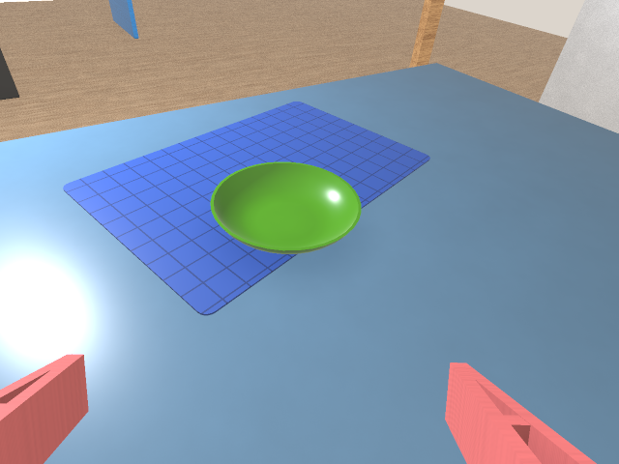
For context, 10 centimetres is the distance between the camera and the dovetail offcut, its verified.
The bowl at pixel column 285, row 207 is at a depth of 42 centimetres.
